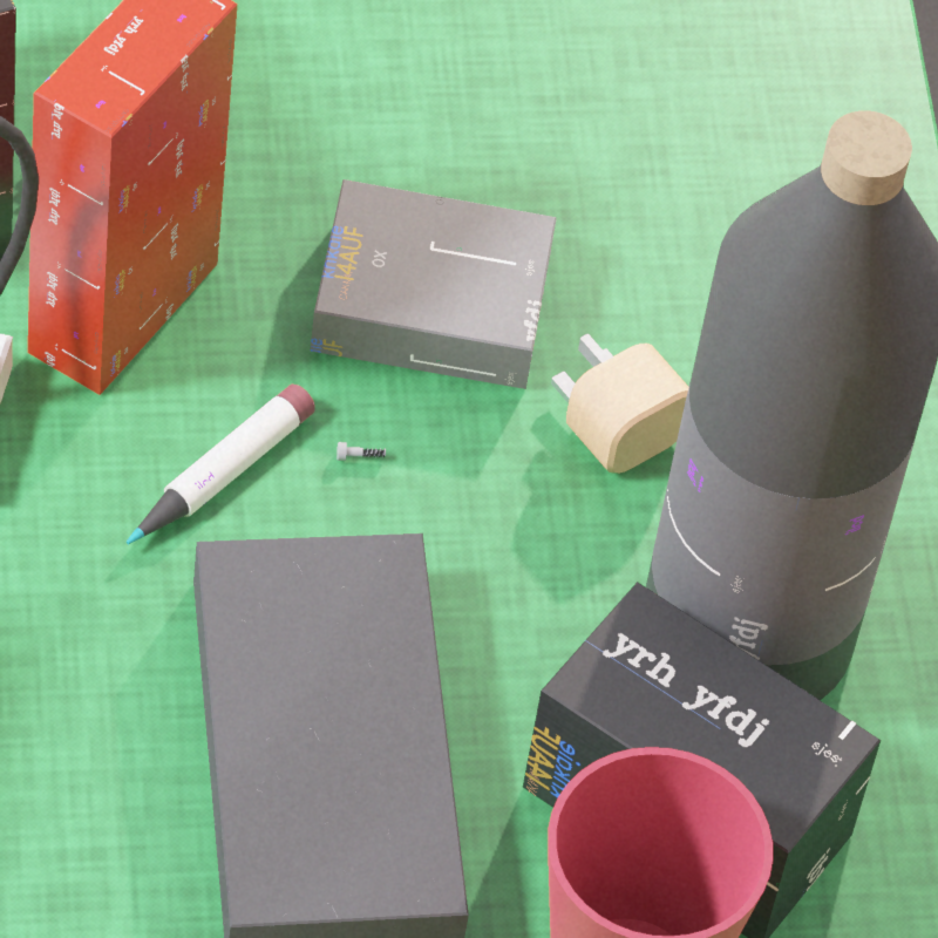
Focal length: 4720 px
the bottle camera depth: 1.71 m
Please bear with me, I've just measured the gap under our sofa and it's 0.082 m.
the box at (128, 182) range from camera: 1.83 m
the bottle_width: 0.09 m
